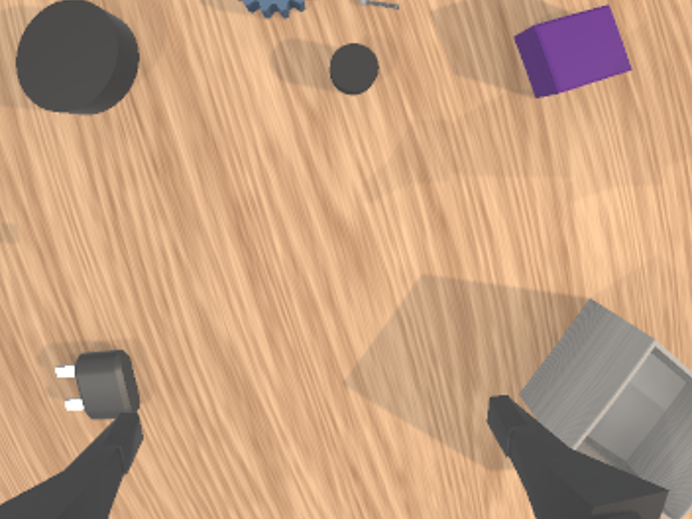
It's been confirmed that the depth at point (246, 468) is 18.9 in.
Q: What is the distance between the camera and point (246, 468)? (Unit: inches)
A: 18.9
